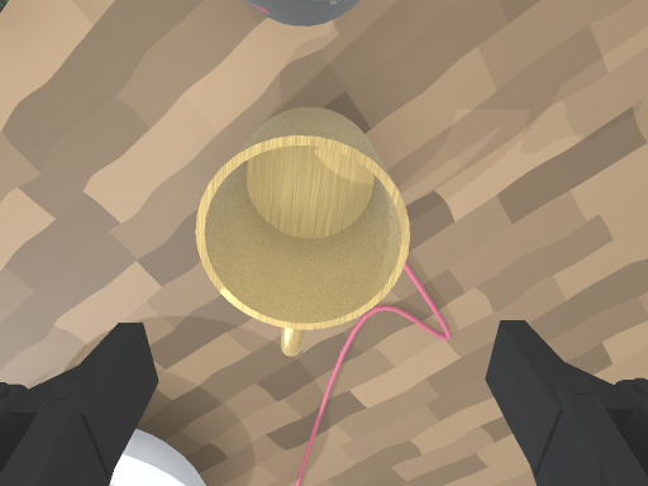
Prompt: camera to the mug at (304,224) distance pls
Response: 21.4 centimeters.

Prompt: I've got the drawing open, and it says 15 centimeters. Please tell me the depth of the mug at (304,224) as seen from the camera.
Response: 15 centimeters.

